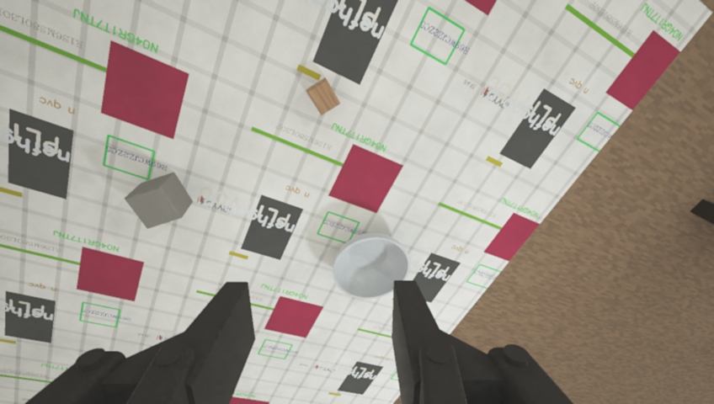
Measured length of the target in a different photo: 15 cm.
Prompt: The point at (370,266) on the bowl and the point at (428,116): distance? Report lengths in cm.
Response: Roughly 19.8cm.

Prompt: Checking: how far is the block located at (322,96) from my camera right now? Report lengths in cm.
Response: Roughly 29.8cm.

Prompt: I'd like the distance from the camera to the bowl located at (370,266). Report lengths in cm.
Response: Roughly 41.6cm.

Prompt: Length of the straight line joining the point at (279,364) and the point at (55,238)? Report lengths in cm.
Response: Roughly 32.7cm.

